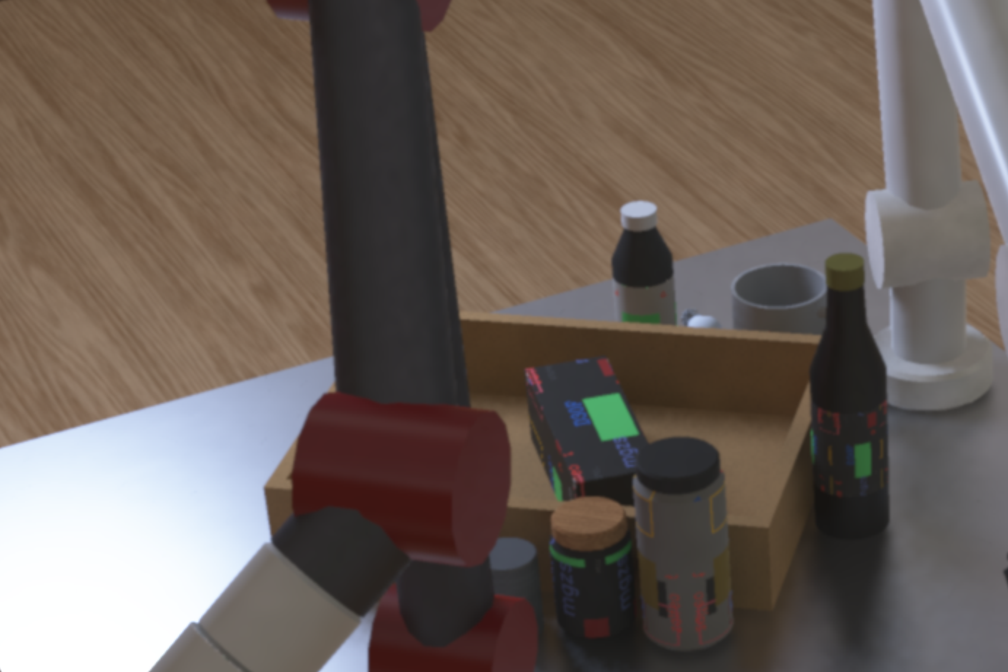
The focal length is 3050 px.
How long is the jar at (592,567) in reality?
I'd put the jar at (592,567) at 0.11m.
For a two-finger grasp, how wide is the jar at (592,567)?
Around 0.06m across.
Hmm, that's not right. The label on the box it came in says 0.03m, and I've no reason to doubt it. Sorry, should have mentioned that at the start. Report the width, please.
0.03m, as you mentioned.
